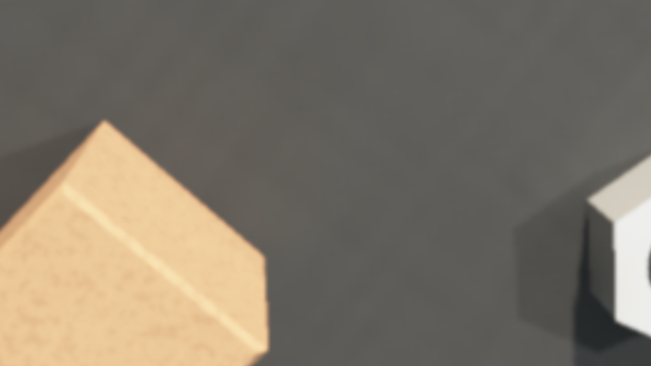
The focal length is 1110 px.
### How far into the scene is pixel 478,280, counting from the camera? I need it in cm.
about 17 cm

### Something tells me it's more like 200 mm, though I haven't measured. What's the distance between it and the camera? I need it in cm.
about 17 cm

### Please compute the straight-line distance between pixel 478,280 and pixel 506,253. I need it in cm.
about 0.6 cm

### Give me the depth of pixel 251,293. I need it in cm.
about 14.5 cm

